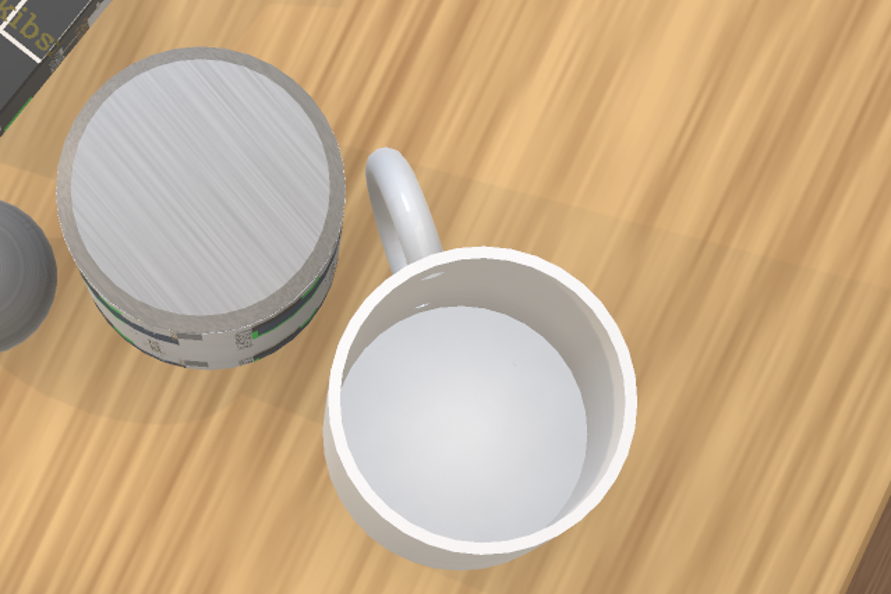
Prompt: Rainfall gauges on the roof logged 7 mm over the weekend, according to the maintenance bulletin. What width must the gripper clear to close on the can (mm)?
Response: 73 mm

